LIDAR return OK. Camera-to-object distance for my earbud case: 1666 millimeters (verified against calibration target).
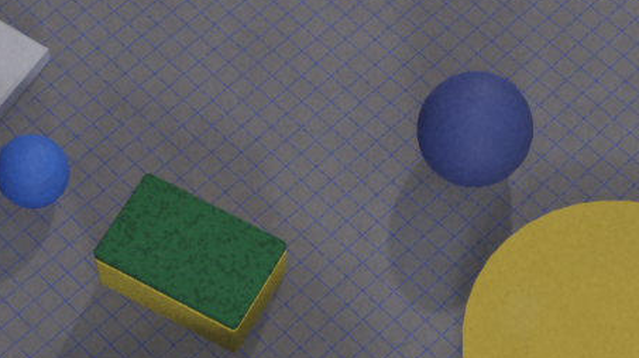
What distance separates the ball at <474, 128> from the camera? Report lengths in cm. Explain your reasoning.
True size ≈ 6.5 cm
Edges: (416, 128), (532, 128)
Size in pixels = 532 - 416 = 116 px
Focal length ≈ 1640 px
Depth = focal length * true size / size in pixels = 1640 * 6.5 / 116 = 91.9 cm
